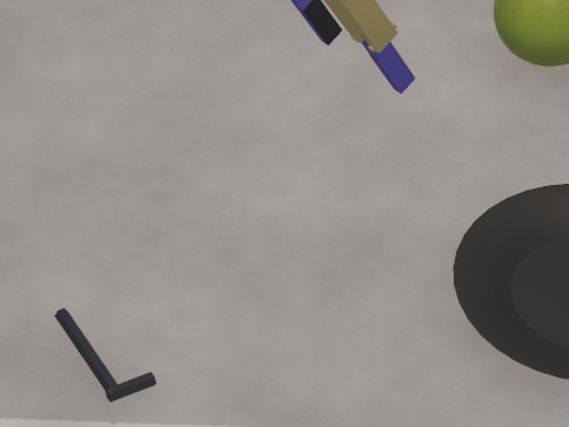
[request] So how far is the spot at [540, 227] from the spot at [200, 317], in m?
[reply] ~0.22 m
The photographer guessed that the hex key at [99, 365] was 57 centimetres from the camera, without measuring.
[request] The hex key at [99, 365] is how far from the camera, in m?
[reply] ~2.05 m
